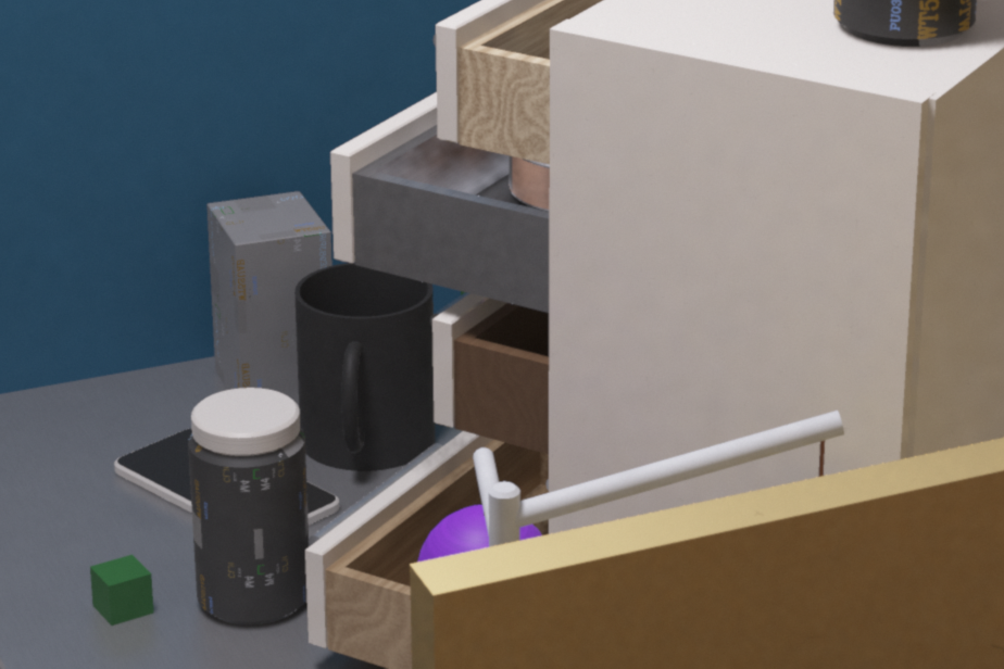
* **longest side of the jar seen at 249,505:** 0.14 m
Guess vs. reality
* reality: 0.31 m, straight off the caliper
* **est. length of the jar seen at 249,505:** 0.31 m
